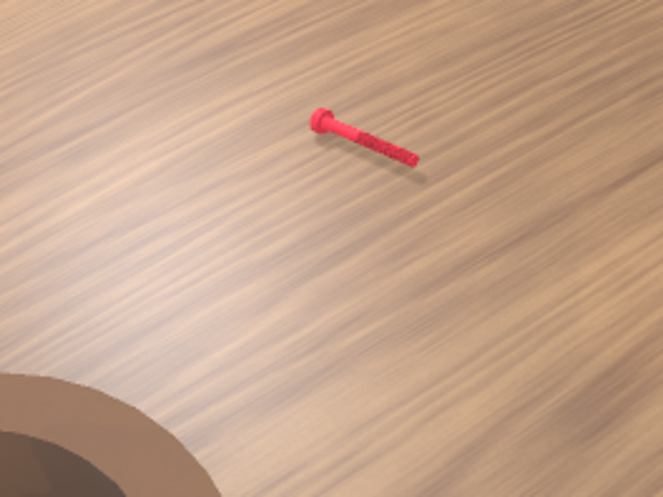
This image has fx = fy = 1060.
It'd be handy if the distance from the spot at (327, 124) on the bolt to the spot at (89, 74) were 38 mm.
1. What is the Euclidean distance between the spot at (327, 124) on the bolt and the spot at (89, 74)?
about 73 mm
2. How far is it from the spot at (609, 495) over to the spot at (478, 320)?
about 43 mm
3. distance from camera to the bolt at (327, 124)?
about 229 mm
